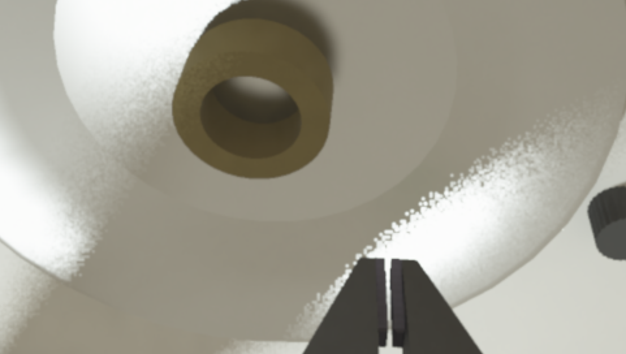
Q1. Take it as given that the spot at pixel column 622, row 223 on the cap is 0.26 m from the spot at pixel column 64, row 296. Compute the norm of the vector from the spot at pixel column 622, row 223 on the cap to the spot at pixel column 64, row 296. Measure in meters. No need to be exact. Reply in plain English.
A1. I get 0.26 m.

